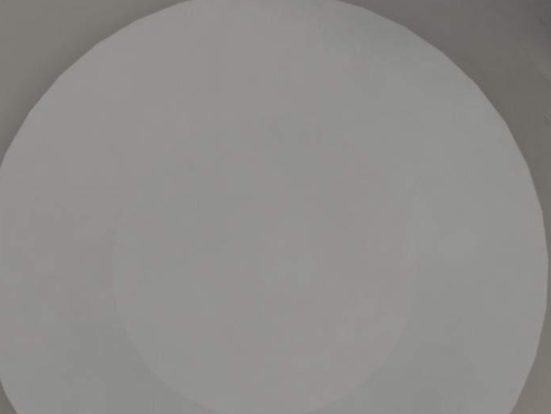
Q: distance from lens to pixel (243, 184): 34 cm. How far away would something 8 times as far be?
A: 272 cm
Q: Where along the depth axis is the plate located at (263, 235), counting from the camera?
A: 33.6 cm
